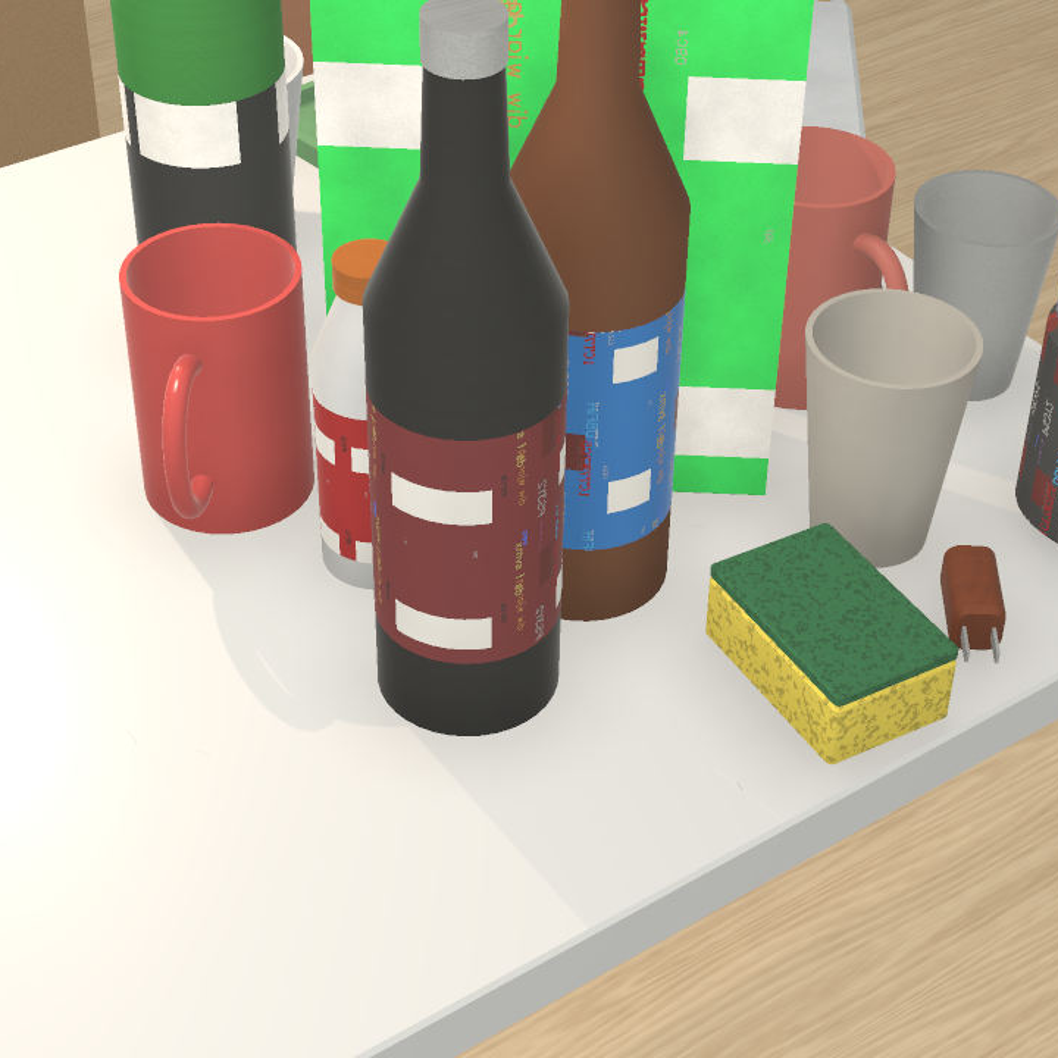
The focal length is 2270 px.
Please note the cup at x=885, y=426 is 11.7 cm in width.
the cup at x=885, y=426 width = 11.7 cm
